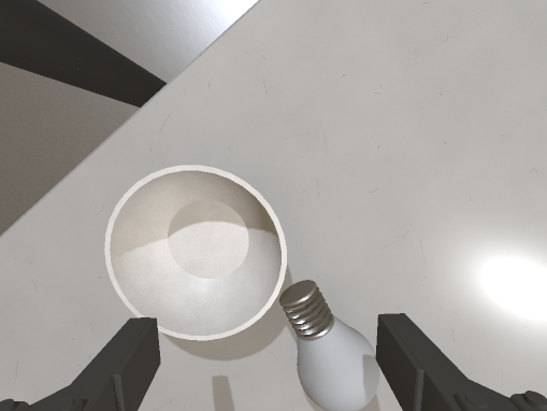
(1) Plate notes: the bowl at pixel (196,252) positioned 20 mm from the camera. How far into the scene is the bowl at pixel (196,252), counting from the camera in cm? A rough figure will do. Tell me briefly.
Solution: It looks closer to 20 centimetres, so I'd double-check that 20 mm.
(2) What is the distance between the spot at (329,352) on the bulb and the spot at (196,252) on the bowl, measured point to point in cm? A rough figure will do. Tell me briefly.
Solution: Somewhere around 10 centimetres.
